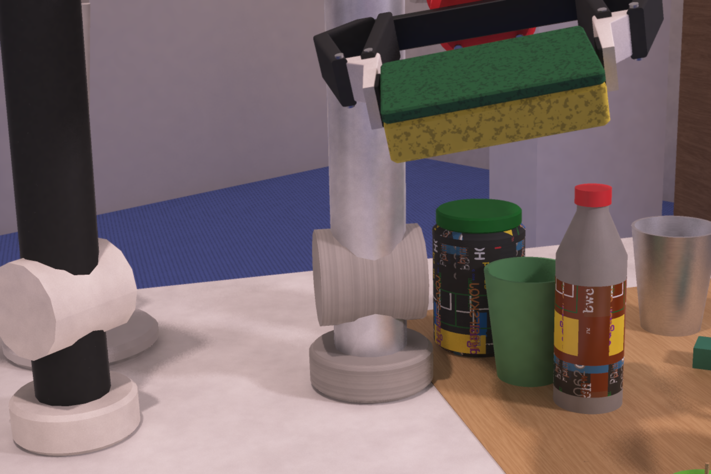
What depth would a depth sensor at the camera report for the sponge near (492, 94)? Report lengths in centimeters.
About 48.1 centimeters
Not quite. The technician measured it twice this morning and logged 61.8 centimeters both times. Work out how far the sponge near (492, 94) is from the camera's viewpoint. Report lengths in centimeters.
61.8 centimeters
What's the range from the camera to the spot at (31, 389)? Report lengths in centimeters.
About 120.7 centimeters
